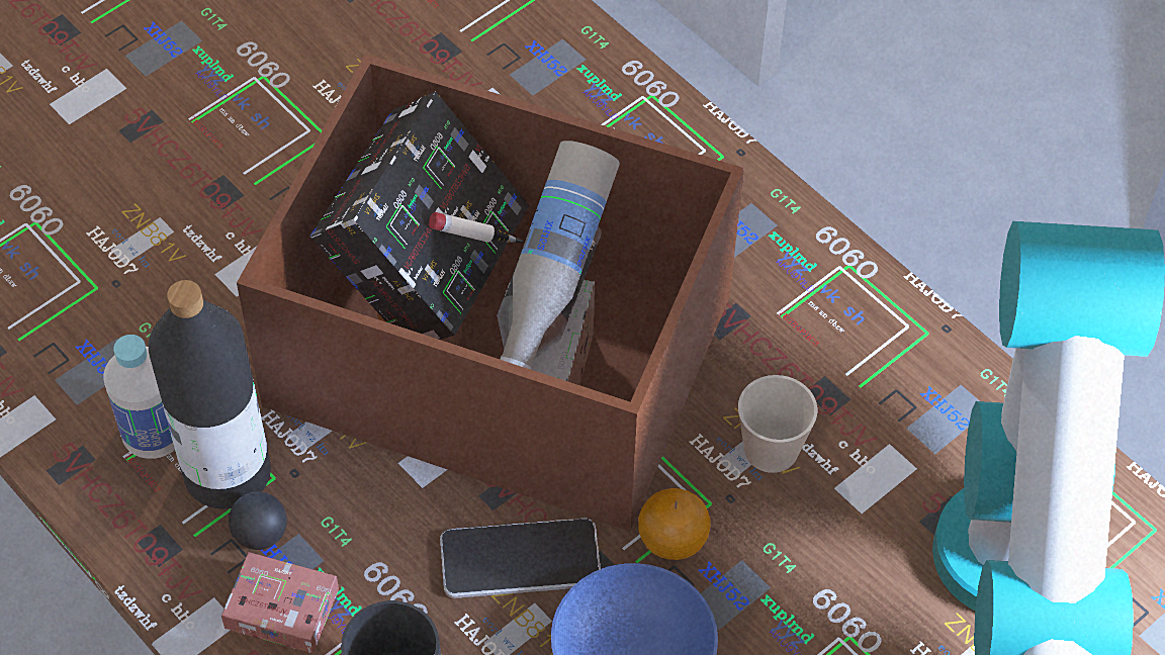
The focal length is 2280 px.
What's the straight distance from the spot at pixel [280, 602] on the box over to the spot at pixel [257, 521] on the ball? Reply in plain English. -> Taking depth into account, the spot at pixel [280, 602] on the box and the spot at pixel [257, 521] on the ball are 0.08 meters apart.
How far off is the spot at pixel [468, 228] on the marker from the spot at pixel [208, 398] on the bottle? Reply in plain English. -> Between the spot at pixel [208, 398] on the bottle and the spot at pixel [468, 228] on the marker, the distance is 0.31 meters.
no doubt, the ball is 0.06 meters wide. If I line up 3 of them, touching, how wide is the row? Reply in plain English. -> It works out to 0.18 meters.
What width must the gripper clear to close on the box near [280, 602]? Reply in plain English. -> Measured across, the box near [280, 602] comes to 0.1 meters.
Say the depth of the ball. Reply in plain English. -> The camera sees the ball at a depth of 2.41 meters.
